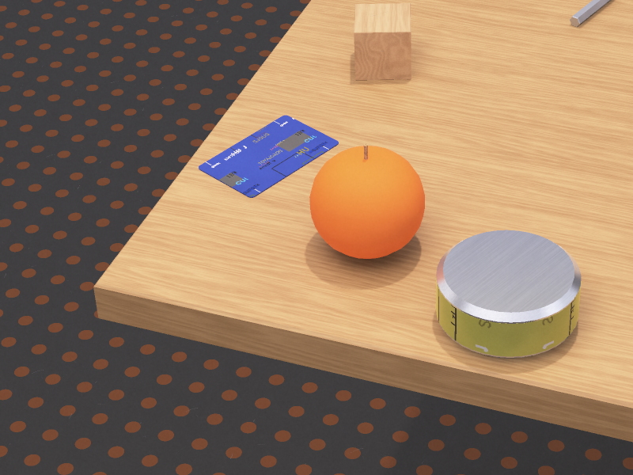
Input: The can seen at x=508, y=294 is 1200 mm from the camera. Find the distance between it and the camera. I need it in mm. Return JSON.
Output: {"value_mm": 1200}
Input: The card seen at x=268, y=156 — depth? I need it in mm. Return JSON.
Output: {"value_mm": 1427}
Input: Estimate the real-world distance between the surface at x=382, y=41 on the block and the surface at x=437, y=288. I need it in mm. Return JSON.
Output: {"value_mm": 348}
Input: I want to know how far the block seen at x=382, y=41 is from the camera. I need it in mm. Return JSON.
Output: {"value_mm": 1493}
